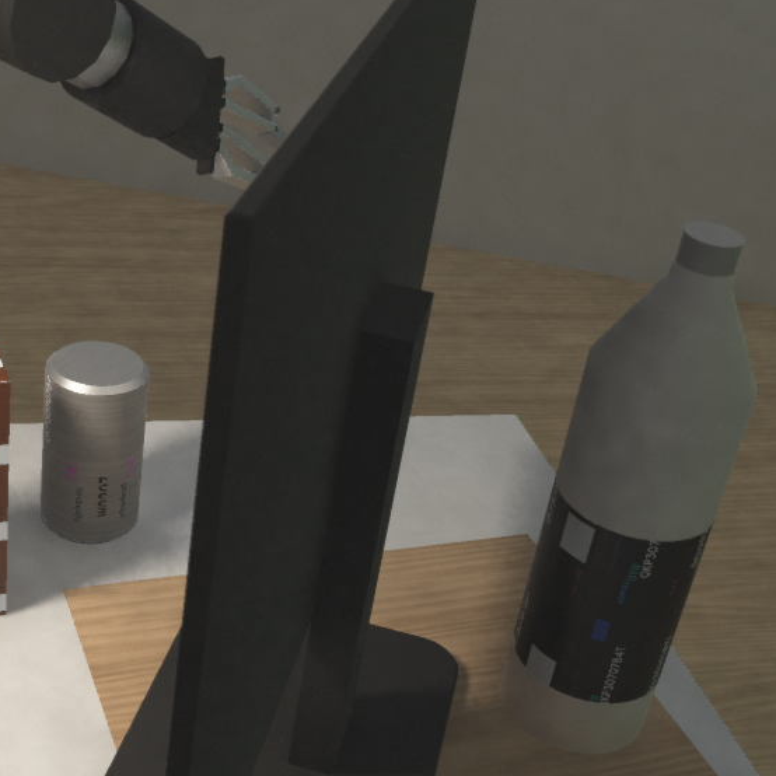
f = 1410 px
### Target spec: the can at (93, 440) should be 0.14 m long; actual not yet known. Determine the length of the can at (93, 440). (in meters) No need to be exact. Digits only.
0.13

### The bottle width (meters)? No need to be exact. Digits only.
0.08

